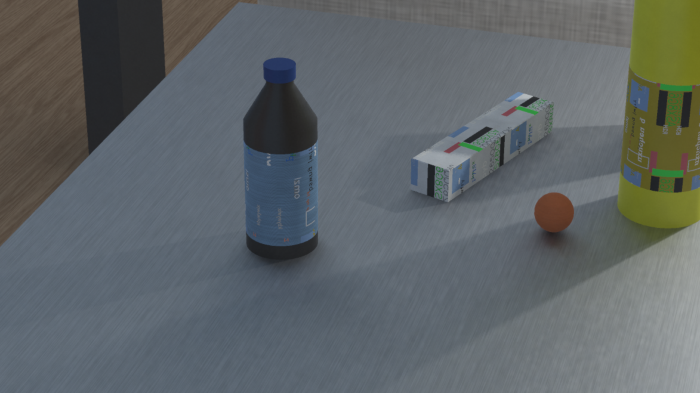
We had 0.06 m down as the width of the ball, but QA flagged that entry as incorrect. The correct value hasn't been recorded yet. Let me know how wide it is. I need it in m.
Around 0.04 m.

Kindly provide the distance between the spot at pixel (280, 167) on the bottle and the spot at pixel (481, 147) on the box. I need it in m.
Around 0.27 m.

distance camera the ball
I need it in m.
Around 1.65 m.

